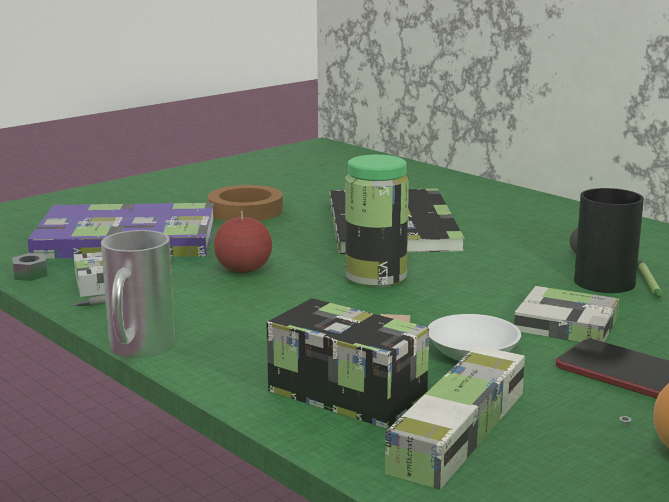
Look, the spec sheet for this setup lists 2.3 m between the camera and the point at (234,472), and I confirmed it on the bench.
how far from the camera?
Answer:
2.3 m
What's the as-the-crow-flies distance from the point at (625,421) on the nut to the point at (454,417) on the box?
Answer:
0.168 m
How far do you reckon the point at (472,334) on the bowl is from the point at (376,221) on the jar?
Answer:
0.19 m
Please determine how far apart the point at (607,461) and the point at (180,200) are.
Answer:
0.88 m
